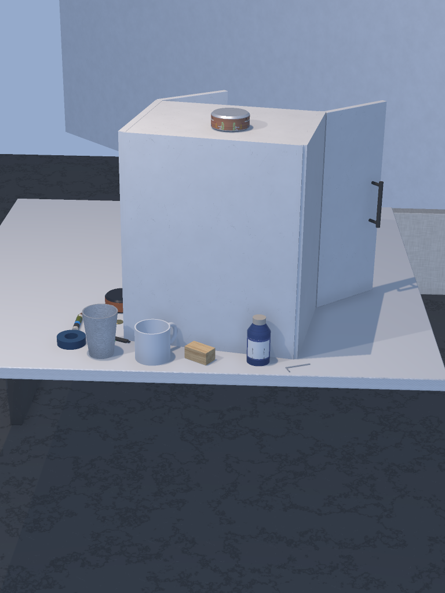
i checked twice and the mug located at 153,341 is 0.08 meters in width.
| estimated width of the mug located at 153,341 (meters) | 0.08 |
